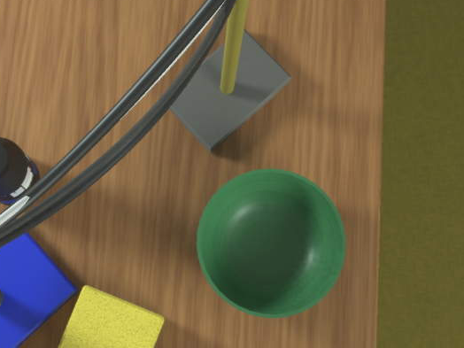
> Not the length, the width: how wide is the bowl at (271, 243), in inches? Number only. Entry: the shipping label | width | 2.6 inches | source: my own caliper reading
4.7
